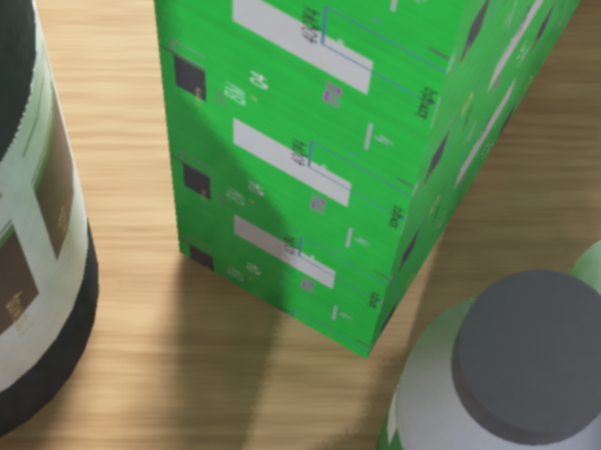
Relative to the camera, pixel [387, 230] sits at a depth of 379 millimetres.
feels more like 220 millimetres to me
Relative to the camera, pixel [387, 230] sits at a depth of 379 millimetres.
